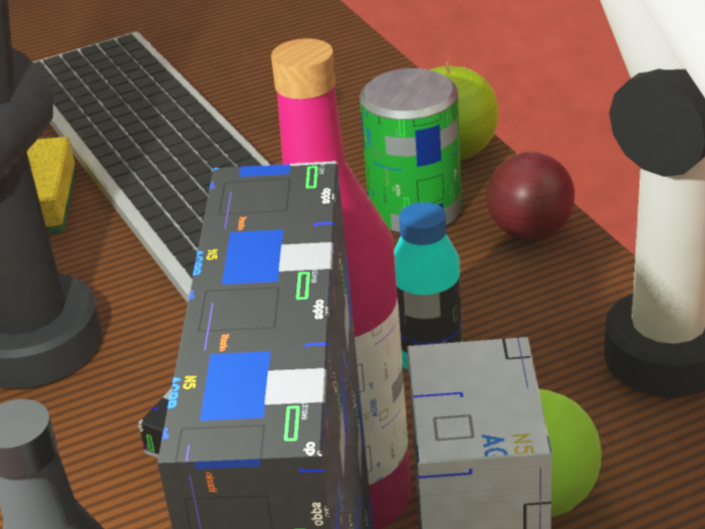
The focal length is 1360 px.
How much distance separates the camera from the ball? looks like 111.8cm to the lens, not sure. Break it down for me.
Physical span ≈ 6.5 cm
Opposite edges: (486, 196), (573, 196)
Span in the image = 573 - 486 = 87 px
Depth = focal length × physical span / span in the image = 1360 × 6.5 / 87 = 101.6 cm
